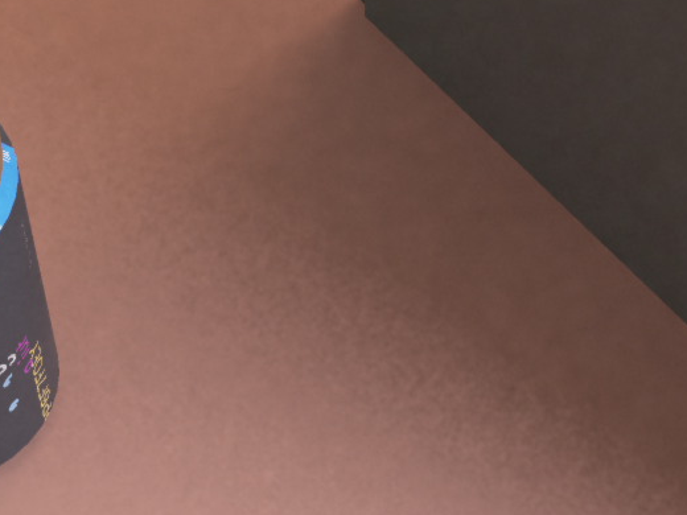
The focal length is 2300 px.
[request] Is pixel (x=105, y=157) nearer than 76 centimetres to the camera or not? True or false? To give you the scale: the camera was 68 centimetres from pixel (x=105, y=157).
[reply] True
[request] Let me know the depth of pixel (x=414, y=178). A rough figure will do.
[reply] 67 centimetres
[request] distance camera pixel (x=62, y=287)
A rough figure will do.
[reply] 65 centimetres
